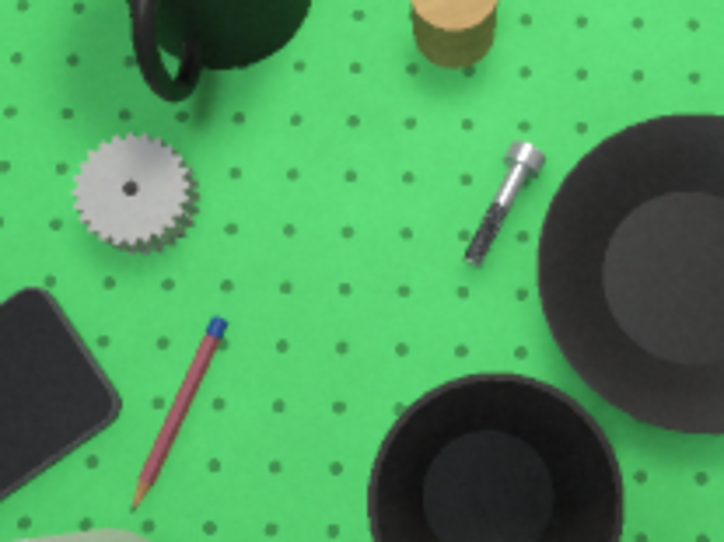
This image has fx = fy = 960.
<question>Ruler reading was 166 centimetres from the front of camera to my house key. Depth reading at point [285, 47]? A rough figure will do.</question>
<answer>around 48 centimetres</answer>
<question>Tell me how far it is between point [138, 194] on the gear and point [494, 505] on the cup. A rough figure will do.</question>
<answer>around 21 centimetres</answer>
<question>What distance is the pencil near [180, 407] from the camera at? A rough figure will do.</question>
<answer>around 44 centimetres</answer>
